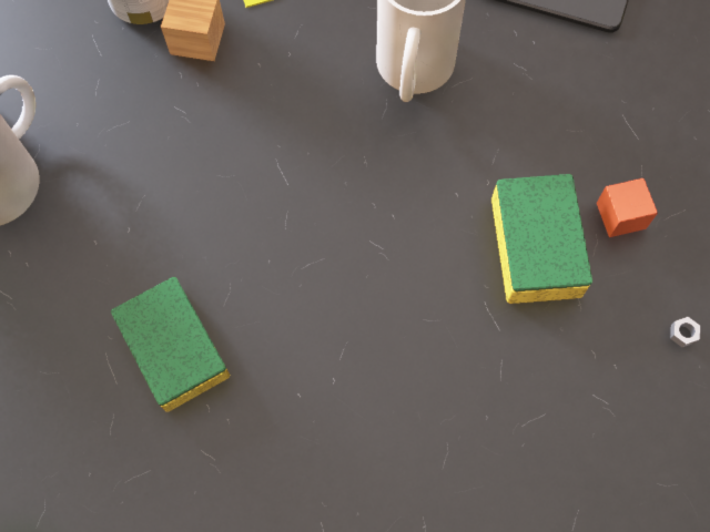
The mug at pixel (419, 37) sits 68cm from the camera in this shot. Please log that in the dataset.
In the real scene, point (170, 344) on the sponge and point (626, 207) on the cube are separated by 36cm, point to point.
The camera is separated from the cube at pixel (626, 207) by 69cm.
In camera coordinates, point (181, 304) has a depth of 67cm.
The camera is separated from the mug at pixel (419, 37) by 68cm.
